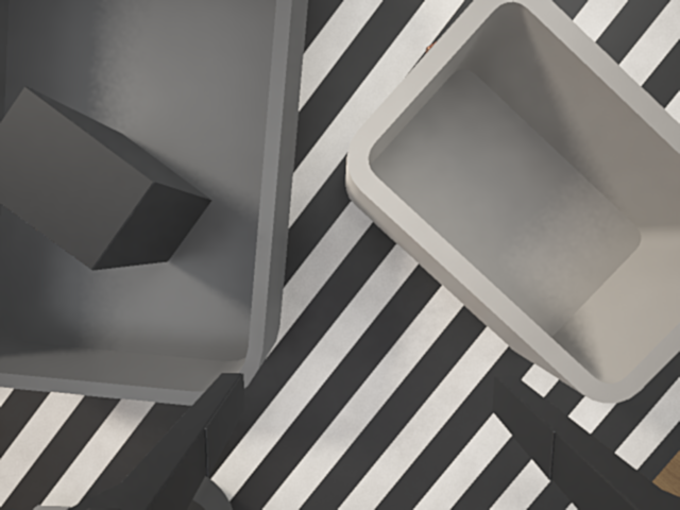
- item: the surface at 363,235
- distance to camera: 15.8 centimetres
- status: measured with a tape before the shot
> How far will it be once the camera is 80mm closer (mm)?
78mm
